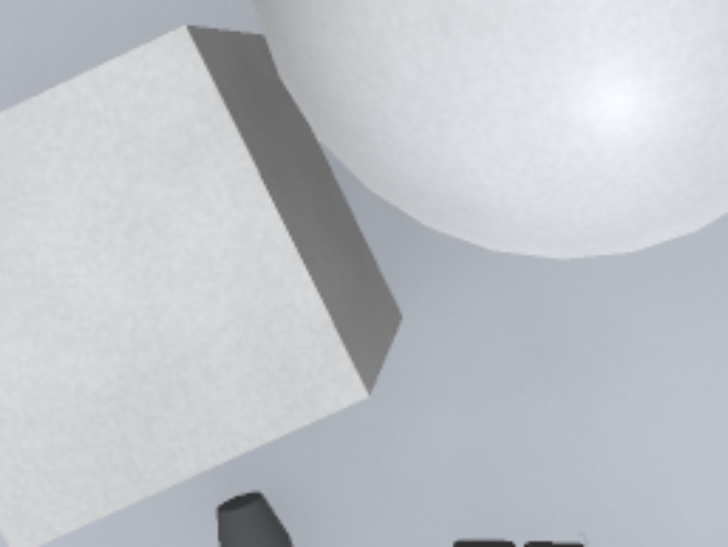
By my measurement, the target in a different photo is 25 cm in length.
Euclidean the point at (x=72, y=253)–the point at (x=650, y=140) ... 6.1 cm.
